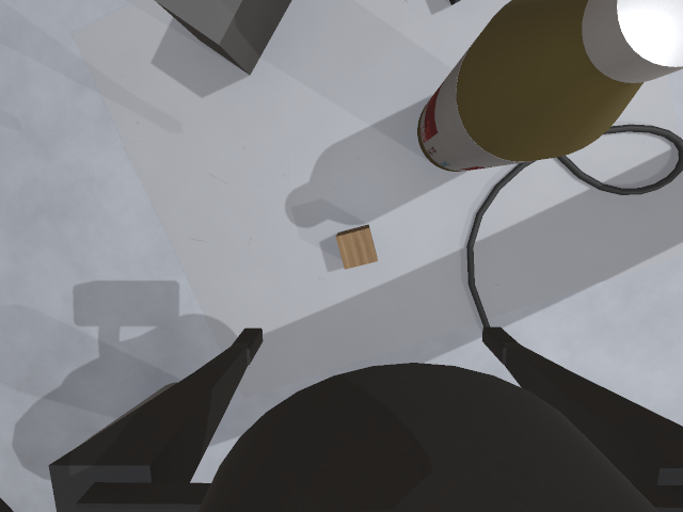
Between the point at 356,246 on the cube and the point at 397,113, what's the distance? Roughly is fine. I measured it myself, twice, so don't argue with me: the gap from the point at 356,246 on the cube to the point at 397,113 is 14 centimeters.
14 centimeters
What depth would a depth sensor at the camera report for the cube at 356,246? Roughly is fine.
Approx. 35 centimeters
